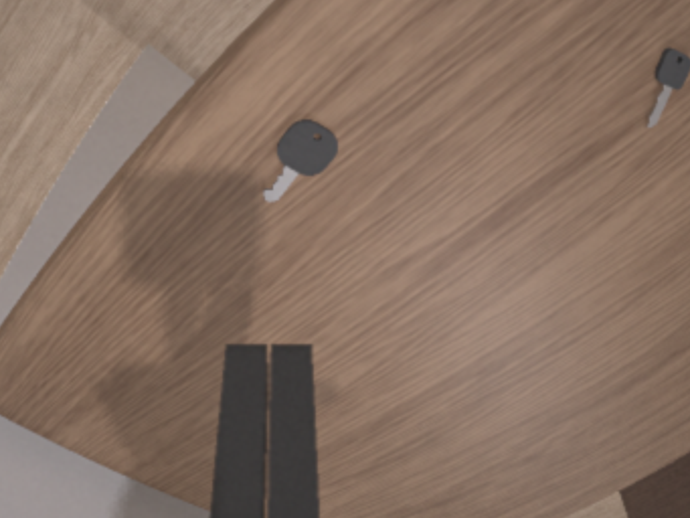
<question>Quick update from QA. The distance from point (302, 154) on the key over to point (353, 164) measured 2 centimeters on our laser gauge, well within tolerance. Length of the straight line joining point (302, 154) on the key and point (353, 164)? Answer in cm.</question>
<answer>2</answer>
